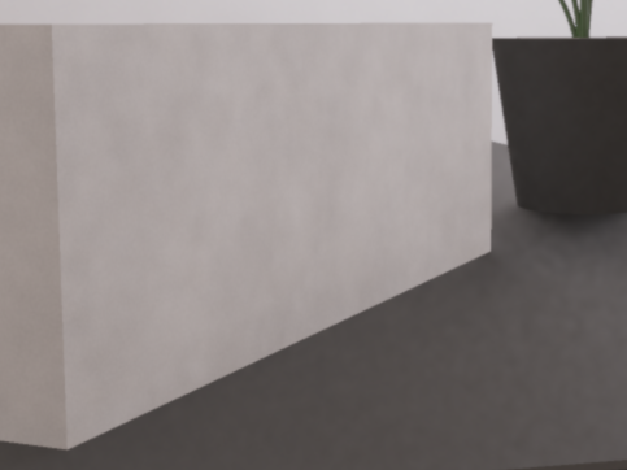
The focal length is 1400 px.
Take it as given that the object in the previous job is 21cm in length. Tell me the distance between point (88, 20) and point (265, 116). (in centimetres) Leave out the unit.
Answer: 329.3
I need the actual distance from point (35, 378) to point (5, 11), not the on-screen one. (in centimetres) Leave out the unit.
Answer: 337.4
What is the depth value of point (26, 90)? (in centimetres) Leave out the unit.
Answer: 39.2
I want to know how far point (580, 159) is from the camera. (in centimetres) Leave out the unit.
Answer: 86.9
